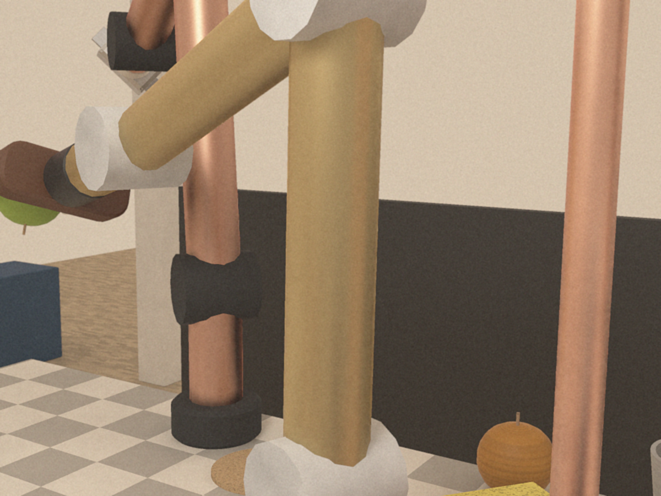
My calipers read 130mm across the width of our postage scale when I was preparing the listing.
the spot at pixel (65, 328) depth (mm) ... 4086
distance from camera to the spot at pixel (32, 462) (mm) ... 726
